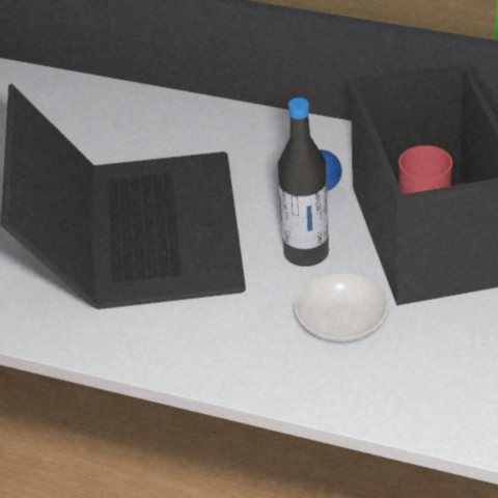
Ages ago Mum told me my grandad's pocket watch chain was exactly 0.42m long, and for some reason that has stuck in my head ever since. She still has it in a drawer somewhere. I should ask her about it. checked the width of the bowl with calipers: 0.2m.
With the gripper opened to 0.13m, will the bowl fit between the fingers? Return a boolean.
False
